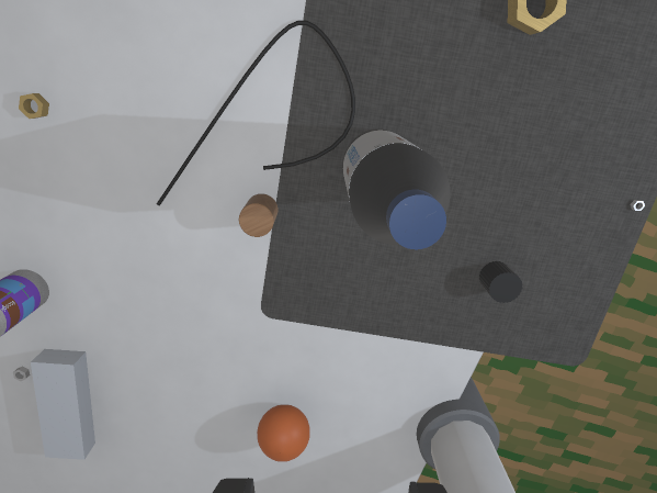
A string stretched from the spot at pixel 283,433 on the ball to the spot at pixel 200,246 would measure 20.6 cm.
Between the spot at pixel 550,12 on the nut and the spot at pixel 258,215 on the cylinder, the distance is 29.1 cm.
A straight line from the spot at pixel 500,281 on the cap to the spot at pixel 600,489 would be 169 cm long.
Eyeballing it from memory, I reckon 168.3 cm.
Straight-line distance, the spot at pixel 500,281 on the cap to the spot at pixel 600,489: 169 cm.
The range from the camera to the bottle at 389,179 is 26.1 cm.
